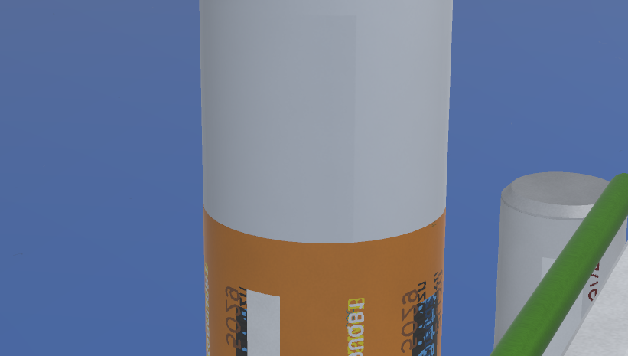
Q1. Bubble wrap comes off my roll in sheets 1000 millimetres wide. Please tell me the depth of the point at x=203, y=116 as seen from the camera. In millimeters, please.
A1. 501 millimetres.

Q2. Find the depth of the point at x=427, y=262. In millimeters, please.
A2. 503 millimetres.

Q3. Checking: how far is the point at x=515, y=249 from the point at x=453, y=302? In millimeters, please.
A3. 237 millimetres.

